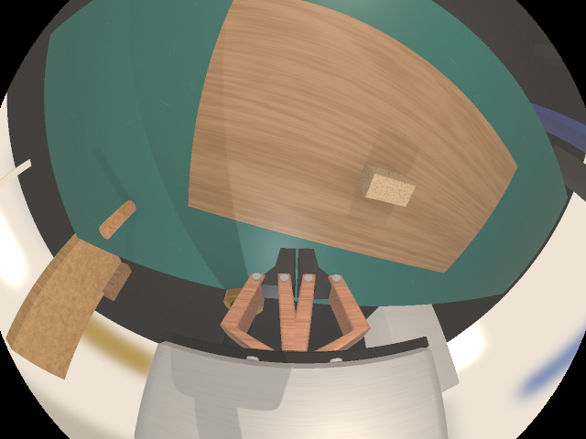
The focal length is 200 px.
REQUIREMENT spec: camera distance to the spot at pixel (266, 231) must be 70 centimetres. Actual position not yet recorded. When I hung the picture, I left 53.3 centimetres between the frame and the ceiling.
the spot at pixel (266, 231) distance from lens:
29.9 centimetres.
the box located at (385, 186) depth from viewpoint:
20.9 centimetres.
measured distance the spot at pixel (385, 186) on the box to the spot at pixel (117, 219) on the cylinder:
39.8 centimetres.
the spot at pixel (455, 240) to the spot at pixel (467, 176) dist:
14.8 centimetres.
